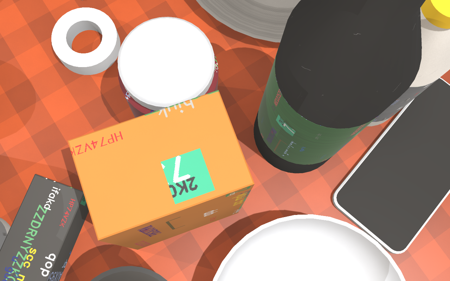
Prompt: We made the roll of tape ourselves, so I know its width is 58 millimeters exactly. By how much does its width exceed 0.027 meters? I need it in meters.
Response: 0.031 meters

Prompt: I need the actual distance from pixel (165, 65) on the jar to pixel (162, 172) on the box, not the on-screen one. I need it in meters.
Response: about 0.082 meters

